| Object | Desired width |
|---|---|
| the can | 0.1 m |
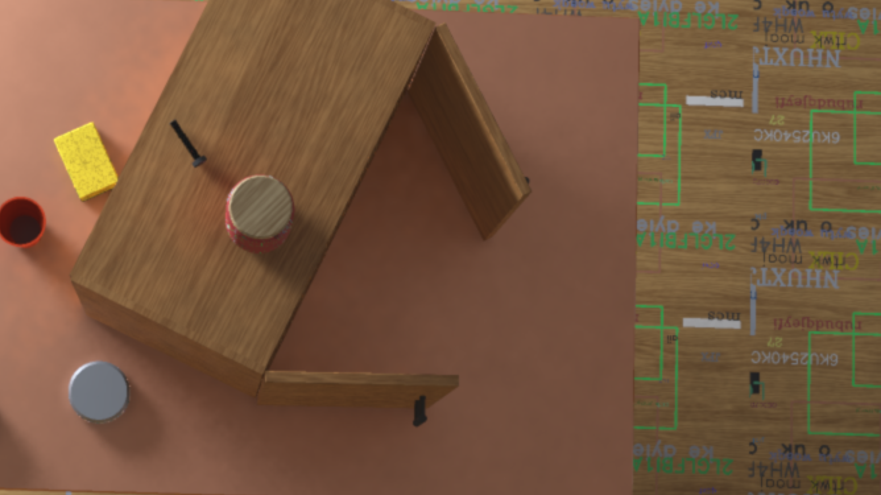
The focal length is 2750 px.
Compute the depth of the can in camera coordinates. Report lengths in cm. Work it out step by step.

Actual size: about 8.3 cm
Edge pixels: (69, 392), (129, 392)
Apparent size = 129 - 69 = 60 px
Depth = focal length * actual size / apparent size = 2750 * 8.3 / 60 = 380.4 cm
